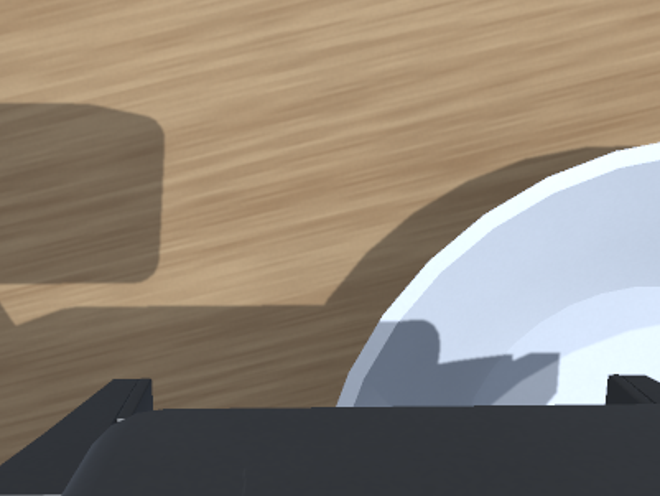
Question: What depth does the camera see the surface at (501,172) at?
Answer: 5.5 inches

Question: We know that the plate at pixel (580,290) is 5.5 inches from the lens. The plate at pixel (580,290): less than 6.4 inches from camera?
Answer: Yes

